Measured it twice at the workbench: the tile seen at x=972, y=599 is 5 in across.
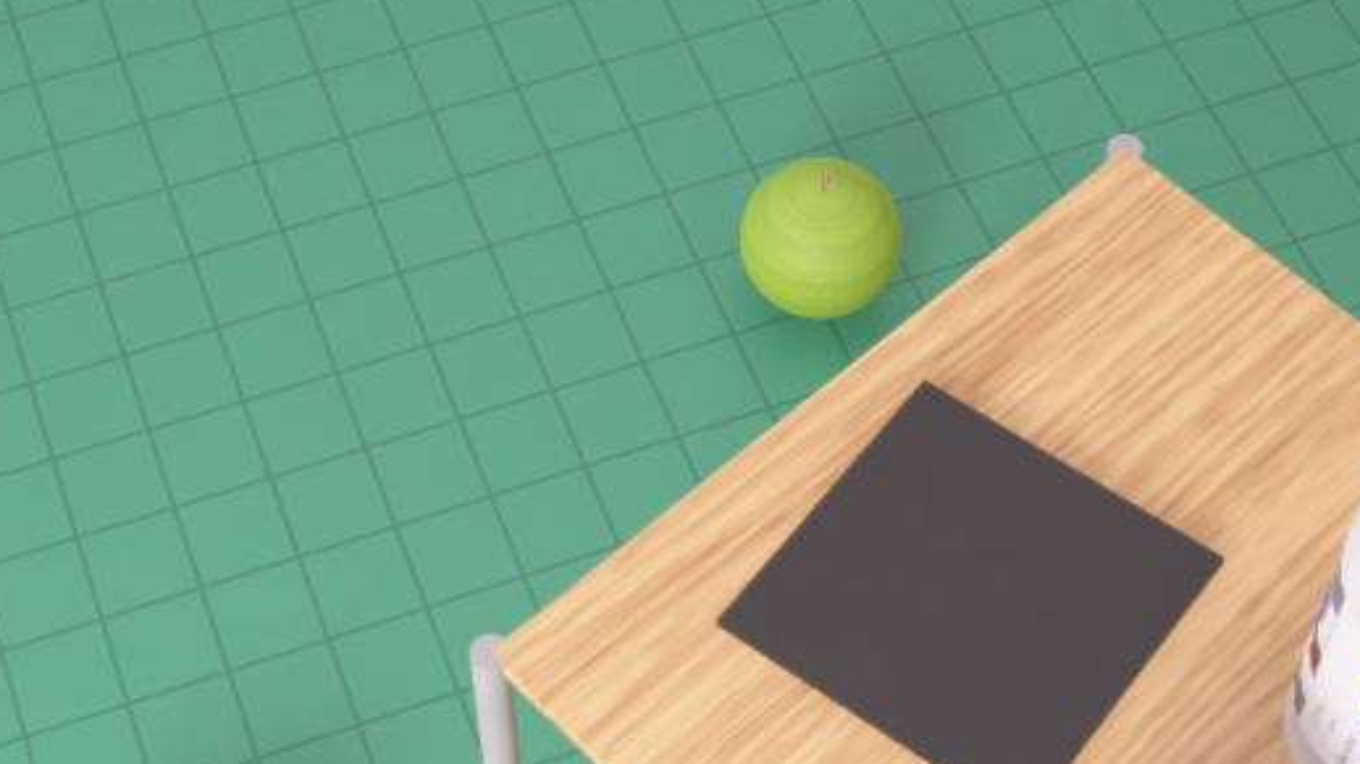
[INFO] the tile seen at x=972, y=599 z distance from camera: 38 in
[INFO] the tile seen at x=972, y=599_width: 5 in
